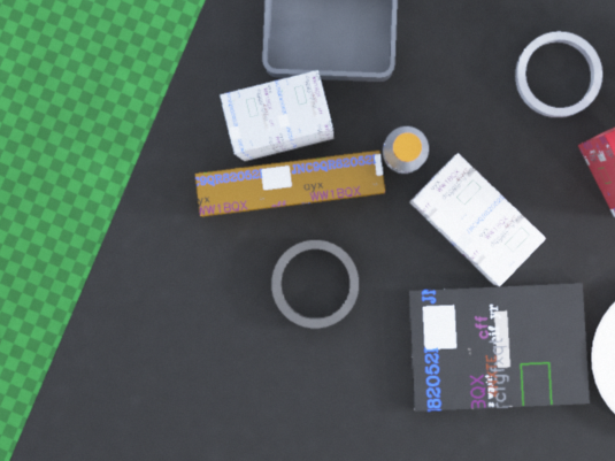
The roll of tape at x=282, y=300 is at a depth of 1.7 m.
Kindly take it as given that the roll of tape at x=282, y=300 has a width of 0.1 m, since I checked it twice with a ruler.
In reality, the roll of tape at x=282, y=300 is 0.1 m wide.
